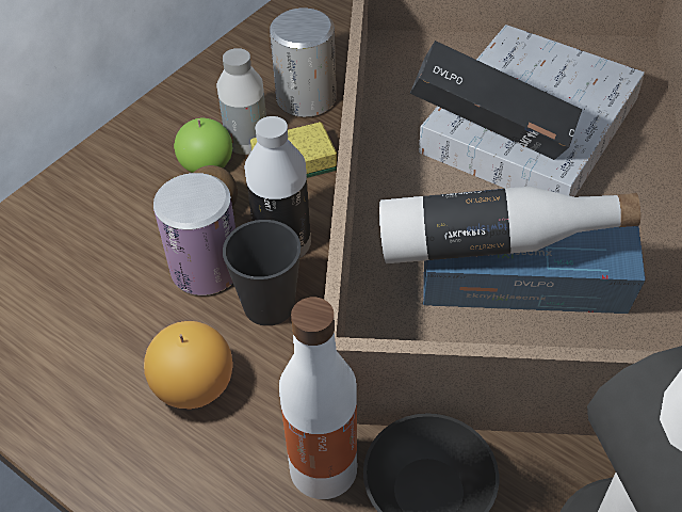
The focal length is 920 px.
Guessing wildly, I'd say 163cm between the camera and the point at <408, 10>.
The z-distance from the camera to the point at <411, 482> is 81cm.
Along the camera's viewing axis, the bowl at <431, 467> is 82cm out.
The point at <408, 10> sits 119cm from the camera.
